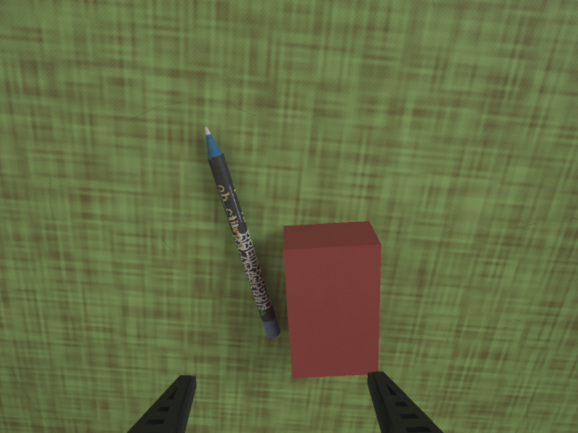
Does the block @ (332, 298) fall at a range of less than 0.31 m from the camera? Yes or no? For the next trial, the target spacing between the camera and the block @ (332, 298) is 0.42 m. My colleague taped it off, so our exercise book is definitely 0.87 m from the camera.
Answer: yes
